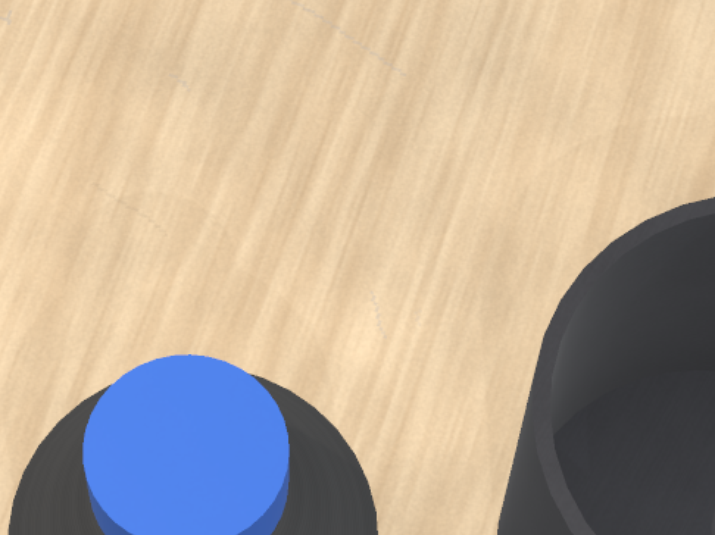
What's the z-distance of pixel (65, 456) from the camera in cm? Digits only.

40.8

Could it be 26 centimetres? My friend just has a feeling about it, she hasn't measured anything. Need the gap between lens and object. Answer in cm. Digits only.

40.8

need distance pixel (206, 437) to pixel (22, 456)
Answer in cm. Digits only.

14

